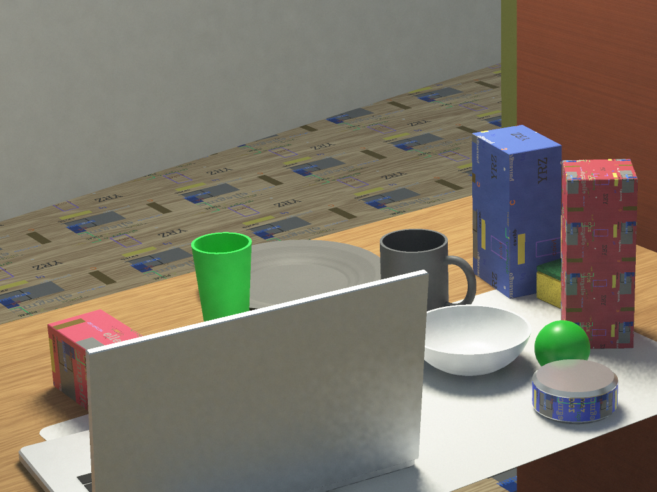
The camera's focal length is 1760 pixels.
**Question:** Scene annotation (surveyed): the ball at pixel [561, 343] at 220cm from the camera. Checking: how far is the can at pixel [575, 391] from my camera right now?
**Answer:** 210cm.

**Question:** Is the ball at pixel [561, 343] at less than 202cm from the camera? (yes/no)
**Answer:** No.

